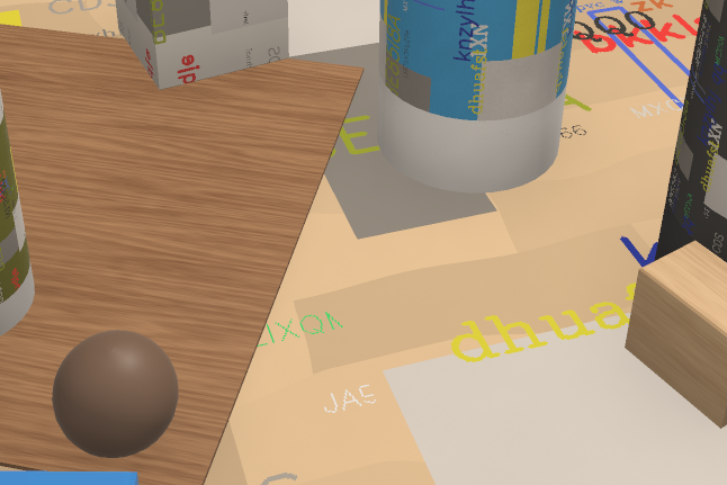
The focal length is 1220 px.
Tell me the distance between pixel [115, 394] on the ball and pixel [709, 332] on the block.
206 millimeters
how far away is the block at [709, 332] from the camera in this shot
428 millimeters
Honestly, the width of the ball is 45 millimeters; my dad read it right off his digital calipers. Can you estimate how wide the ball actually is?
45 millimeters
